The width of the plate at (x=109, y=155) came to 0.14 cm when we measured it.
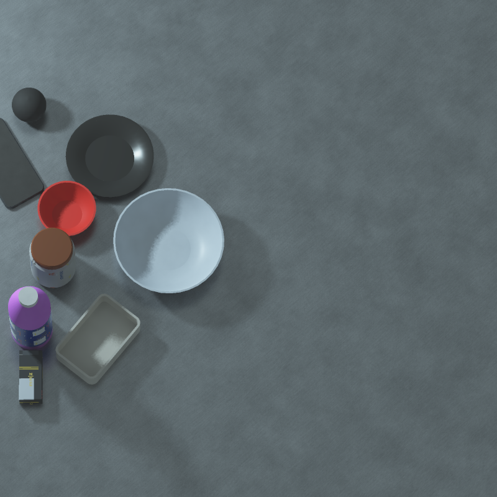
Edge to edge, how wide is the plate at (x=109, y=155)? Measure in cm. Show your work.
0.14 cm can't be right, so I'll go by the picture.
Distance ≈ 430.4 cm
Opposite edges: (74, 130), (145, 179)
Span in the image = sqrt((145 - 74)^2 + (179 - 130)^2) = 86 px
Focal length ≈ 2640 px
Real span = distance * span in the image / focal length = 430.4 * 86 / 2640 = 14.0 cm
